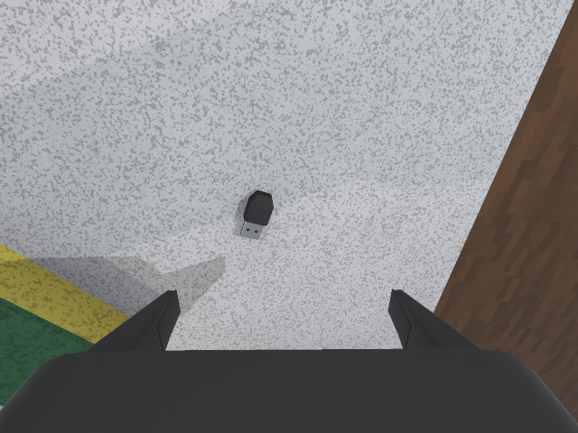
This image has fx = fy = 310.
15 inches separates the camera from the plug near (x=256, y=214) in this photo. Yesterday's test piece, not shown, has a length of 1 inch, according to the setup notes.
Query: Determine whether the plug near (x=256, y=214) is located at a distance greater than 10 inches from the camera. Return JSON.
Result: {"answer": true}
